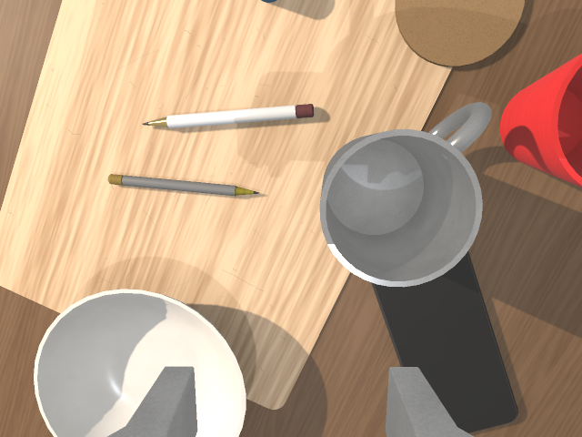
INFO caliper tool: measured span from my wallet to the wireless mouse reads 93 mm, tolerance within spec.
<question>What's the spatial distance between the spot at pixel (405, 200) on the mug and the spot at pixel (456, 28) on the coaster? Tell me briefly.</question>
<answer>~124 mm</answer>
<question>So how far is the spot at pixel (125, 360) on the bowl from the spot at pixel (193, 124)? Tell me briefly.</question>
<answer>It comes to 211 mm.</answer>
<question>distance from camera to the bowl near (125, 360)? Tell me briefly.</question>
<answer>Close to 352 mm.</answer>
